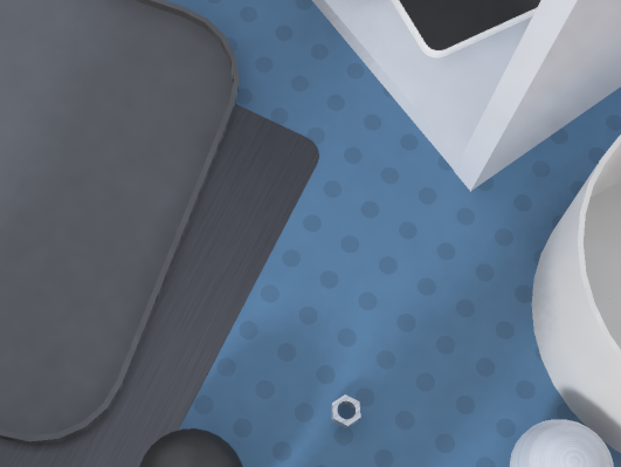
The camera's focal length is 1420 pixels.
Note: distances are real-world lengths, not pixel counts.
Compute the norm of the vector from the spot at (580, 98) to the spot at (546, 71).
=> 13.2 cm
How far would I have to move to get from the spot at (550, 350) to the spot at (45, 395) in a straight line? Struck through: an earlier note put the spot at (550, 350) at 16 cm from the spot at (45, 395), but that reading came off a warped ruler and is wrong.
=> 29.7 cm
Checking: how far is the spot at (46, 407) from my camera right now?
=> 83 cm
